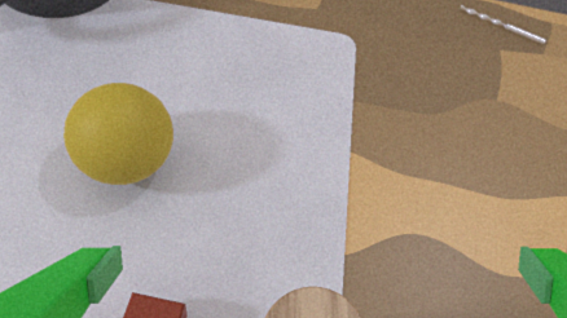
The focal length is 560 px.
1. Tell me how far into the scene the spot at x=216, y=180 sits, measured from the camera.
31.7cm
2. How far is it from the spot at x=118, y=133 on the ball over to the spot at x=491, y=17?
28.5cm
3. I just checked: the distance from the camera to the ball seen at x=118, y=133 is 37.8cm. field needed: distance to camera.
37.8cm
